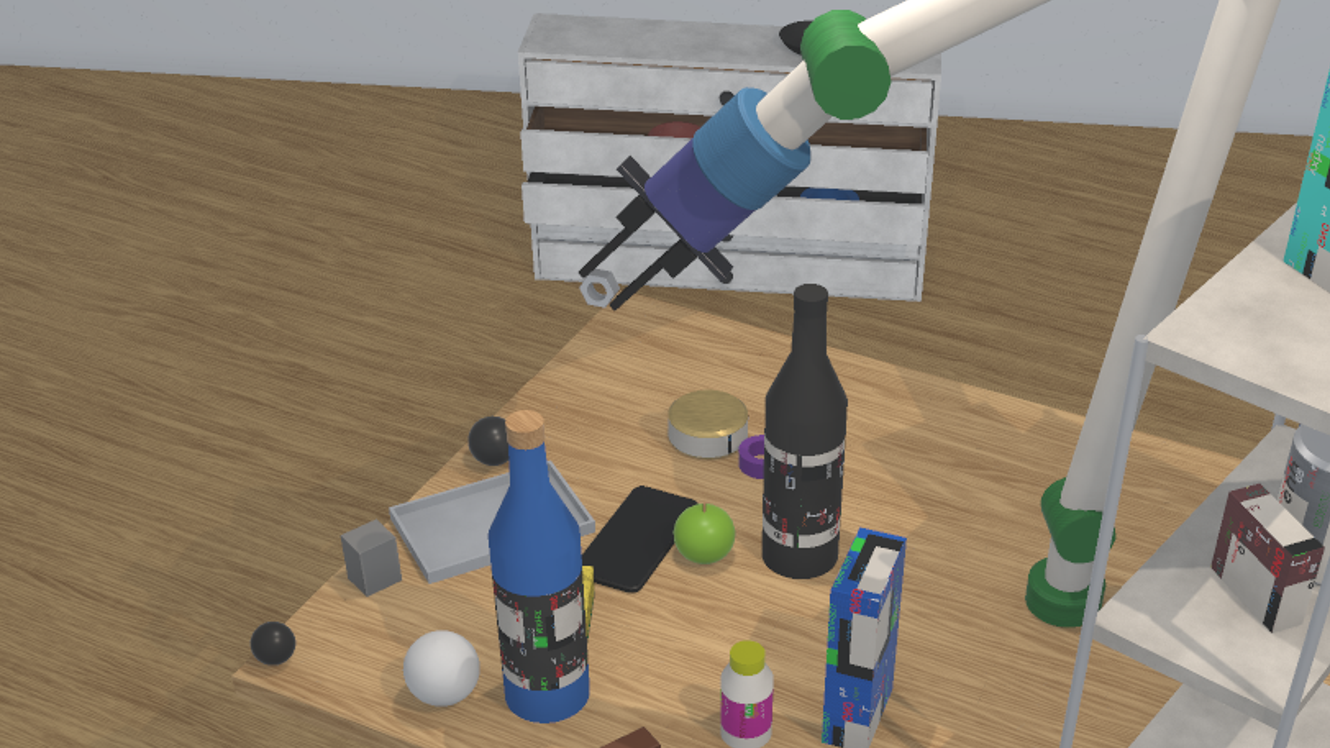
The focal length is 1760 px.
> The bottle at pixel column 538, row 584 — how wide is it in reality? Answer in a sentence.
My estimate is 0.07 metres.
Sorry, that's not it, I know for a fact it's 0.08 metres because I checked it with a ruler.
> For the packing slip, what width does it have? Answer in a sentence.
The answer is 0.08 metres.
